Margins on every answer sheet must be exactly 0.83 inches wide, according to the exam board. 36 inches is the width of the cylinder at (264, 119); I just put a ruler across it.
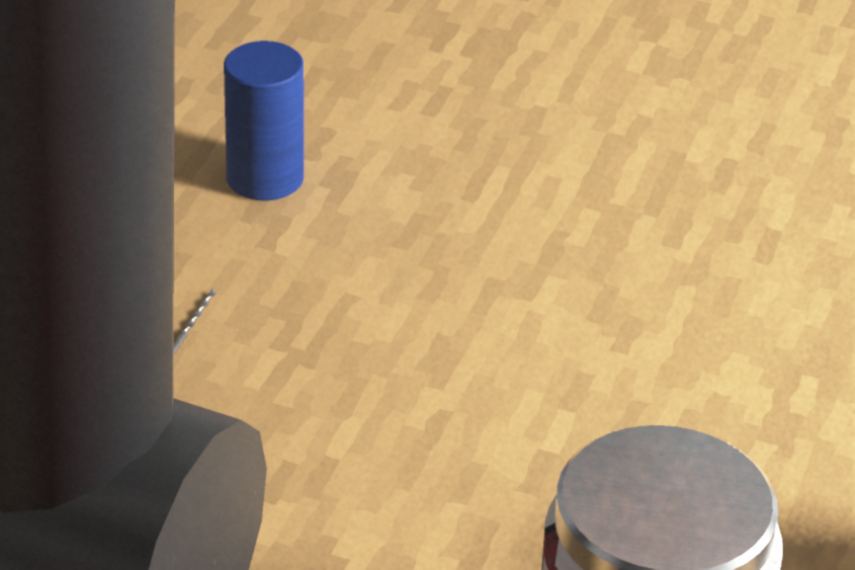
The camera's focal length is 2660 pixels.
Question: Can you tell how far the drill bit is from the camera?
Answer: About 46 inches

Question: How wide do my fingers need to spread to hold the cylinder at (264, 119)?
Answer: About 1.4 inches, going by the photo. Is 36 inches a typo?

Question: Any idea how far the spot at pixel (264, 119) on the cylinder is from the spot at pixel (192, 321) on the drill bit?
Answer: About 4.1 inches

